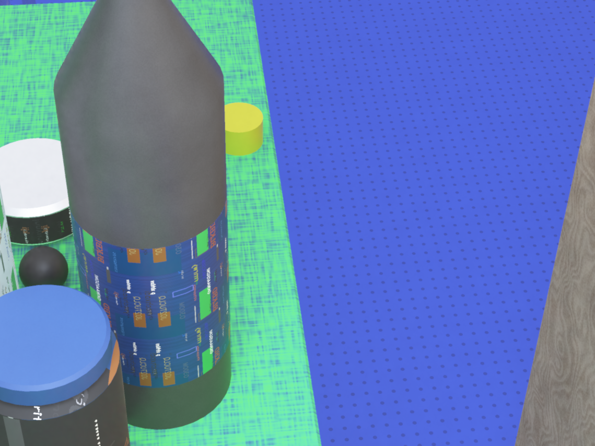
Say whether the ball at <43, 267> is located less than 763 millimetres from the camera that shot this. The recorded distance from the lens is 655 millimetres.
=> yes
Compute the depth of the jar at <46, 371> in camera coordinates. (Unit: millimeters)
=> 482 millimetres
